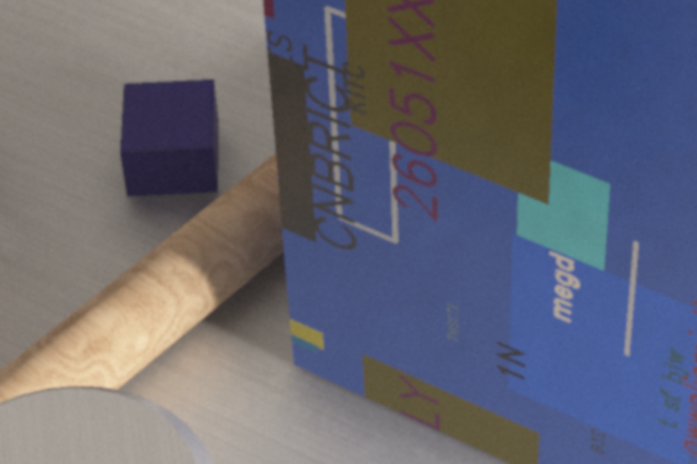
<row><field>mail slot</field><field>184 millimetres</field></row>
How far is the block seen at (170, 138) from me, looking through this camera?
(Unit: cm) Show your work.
True span ≈ 3.0 cm
Edge pixels: (121, 140), (219, 135)
Apparent span = sqrt((219 - 121)^2 + (140 - 135)^2) = 98 px
Focal length ≈ 2180 px
Distance from the camera = focal length * true span / apparent span = 2180 * 3.0 / 98 = 66.7 cm
